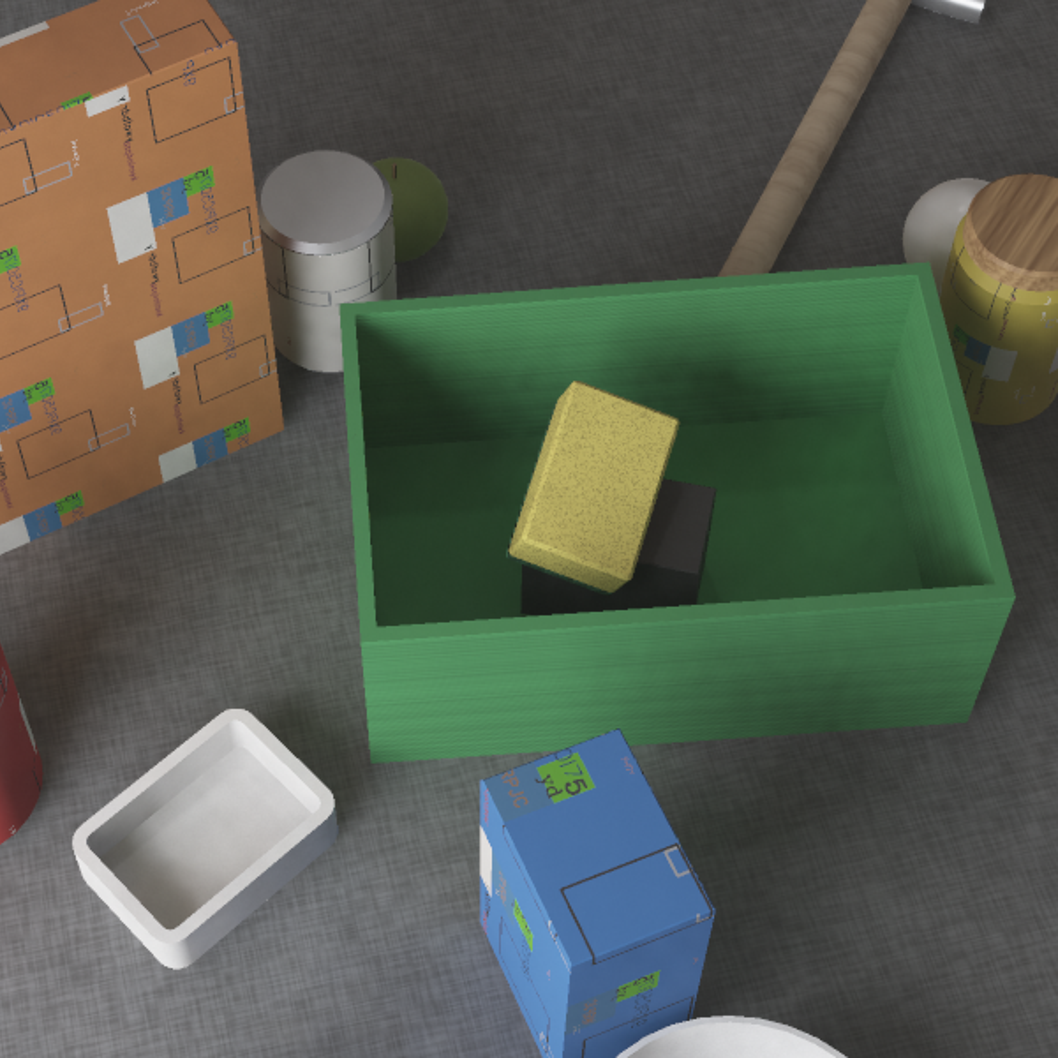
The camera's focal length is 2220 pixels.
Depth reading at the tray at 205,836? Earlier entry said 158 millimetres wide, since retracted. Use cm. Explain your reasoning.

Physical size: about 11.5 cm
Opposite edges: (115, 913), (296, 759)
Size in the image = sqrt((296 - 115)^2 + (913 - 759)^2) = 238 px
Depth = focal length * physical size / size in the image = 2220 * 11.5 / 238 = 107.3 cm
